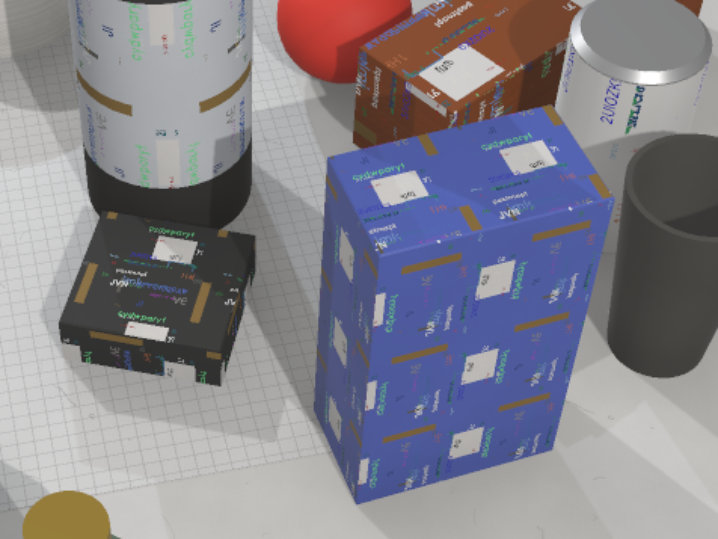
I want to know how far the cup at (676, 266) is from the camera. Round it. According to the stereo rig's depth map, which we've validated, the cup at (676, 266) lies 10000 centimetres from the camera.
I think there's been a mix-up: it looks like 72 centimetres, not 10000 centimetres.
